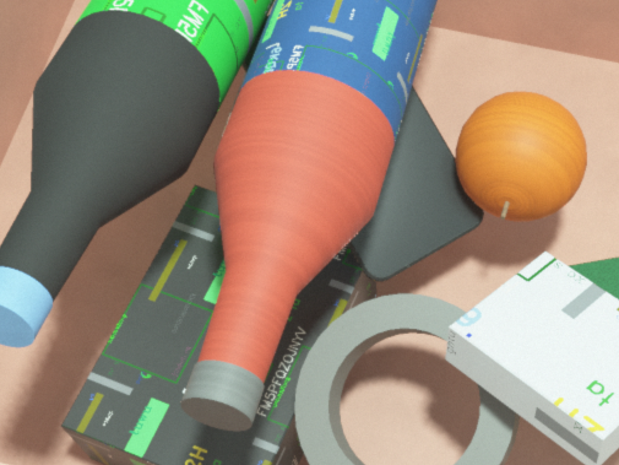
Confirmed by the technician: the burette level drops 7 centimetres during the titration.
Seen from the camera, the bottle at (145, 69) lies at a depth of 52.3 centimetres.
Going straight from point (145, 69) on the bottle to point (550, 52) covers 33.4 centimetres.
